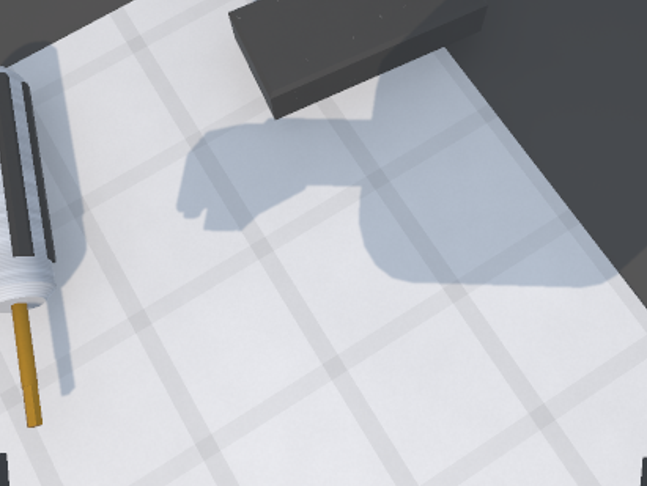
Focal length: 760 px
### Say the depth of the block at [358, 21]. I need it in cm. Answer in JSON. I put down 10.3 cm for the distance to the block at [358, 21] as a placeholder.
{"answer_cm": 21.2}

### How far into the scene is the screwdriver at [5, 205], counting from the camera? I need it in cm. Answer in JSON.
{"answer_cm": 19.7}

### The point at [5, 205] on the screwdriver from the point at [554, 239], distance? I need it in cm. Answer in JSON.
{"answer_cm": 14.8}

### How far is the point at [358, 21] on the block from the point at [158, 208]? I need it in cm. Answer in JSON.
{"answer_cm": 7.8}

